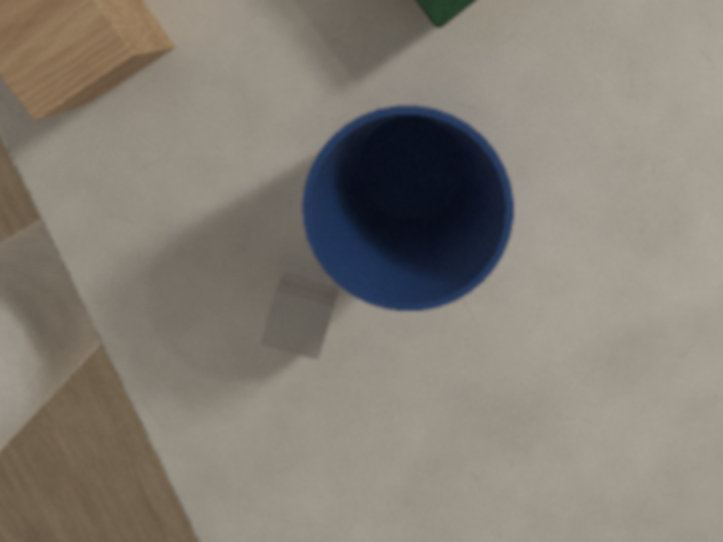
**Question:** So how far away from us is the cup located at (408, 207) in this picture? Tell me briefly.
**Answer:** Depth: 40.8 centimeters.

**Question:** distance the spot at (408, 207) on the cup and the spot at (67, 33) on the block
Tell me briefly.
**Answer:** Close to 15.7 centimeters.

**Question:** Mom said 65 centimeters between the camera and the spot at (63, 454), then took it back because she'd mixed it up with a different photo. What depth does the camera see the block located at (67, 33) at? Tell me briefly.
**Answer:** 34.2 centimeters or so.

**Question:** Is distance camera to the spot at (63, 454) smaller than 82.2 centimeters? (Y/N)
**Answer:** N

